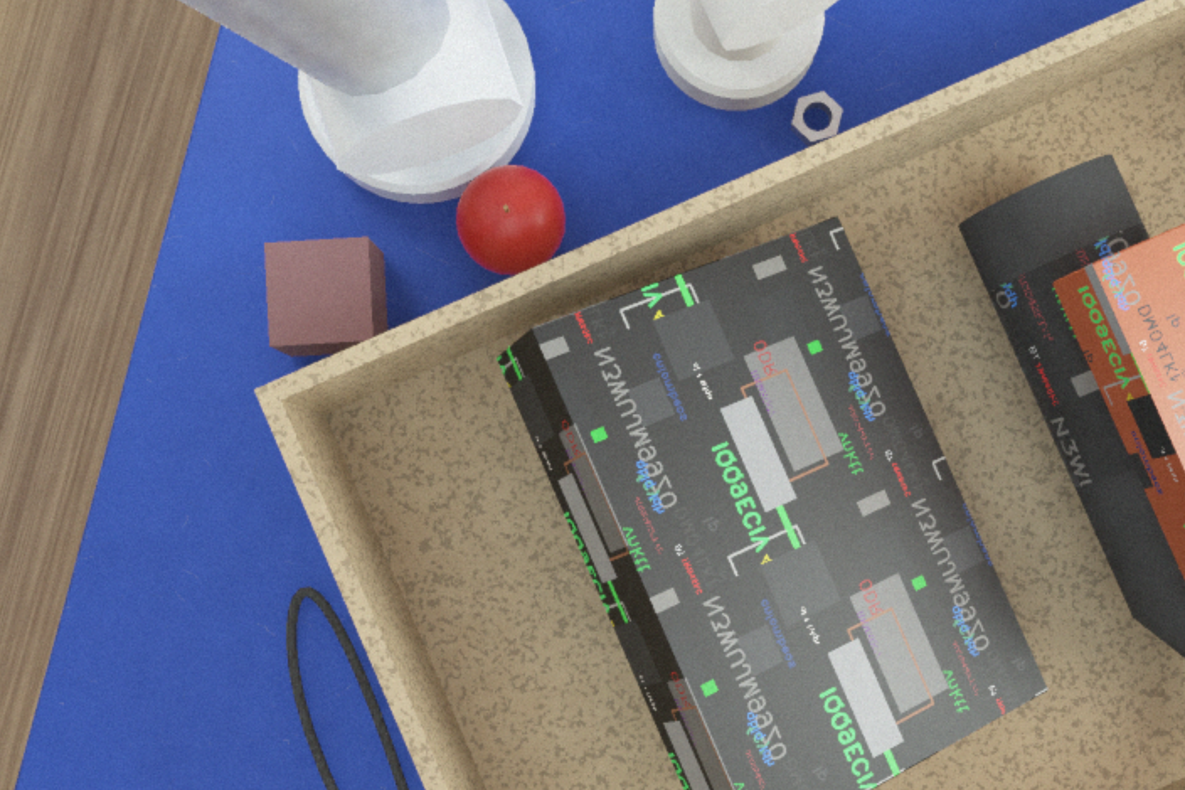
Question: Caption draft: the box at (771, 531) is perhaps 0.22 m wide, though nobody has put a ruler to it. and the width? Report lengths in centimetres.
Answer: 19.8 cm

